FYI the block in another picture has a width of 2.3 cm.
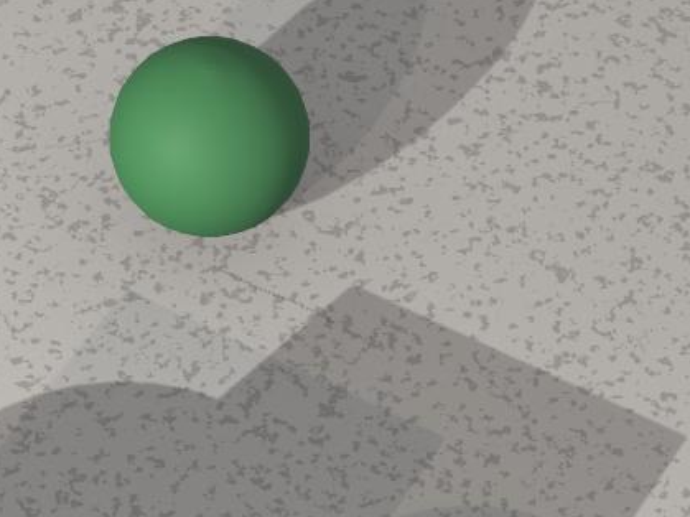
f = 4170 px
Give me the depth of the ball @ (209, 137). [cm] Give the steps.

Real size: about 4.2 cm
Edges: (111, 136), (308, 136)
Apparent size = 308 - 111 = 197 px
Distance = focal length * real size / apparent size = 4170 * 4.2 / 197 = 88.9 cm
